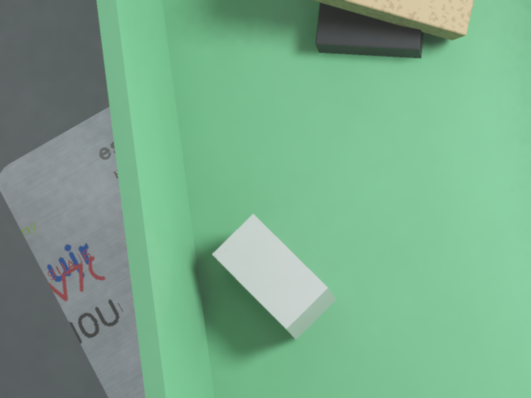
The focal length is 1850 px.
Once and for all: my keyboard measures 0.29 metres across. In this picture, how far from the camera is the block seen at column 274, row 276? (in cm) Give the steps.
Actual size ≈ 3.9 cm
Edges: (254, 297), (295, 255)
Size in the image = √((295 - 254)² + (297 - 255)²) = 59 px
Depth = focal length · actual size / size in the image = 1850 · 3.9 / 59 = 122.3 cm
